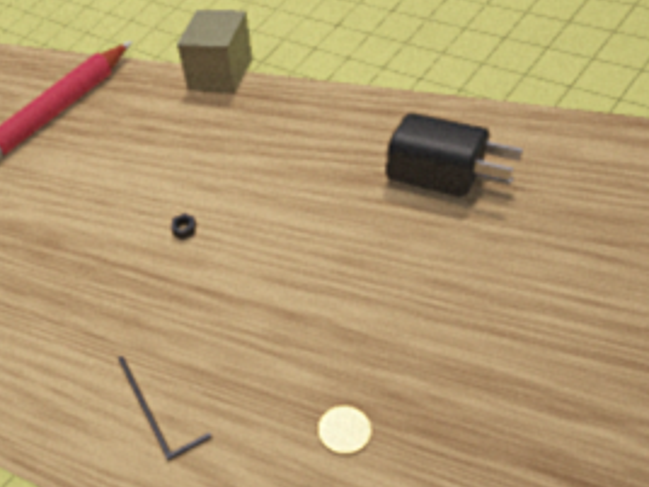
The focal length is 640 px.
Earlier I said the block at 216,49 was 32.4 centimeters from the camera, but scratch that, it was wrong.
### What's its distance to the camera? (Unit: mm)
403

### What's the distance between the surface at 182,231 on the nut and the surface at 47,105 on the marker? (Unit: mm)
151

